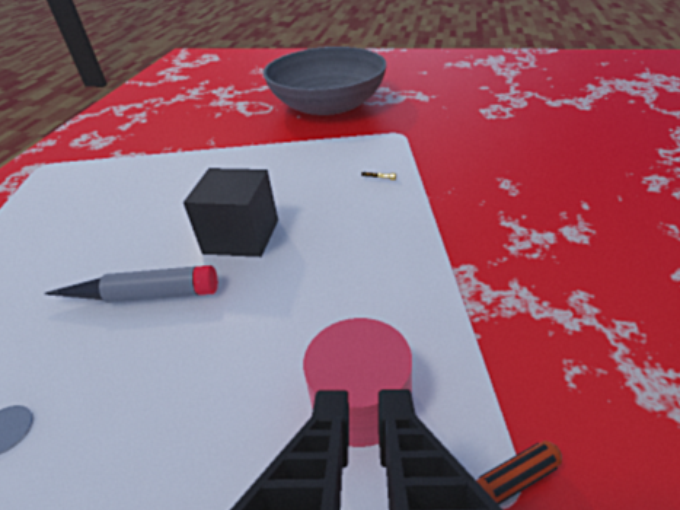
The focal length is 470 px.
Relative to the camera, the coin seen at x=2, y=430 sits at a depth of 9 inches.
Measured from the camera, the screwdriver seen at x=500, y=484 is 7 inches away.
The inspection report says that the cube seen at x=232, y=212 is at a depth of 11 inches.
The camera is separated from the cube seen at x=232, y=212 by 11 inches.
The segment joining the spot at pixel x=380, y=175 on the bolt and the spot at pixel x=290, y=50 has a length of 14 inches.
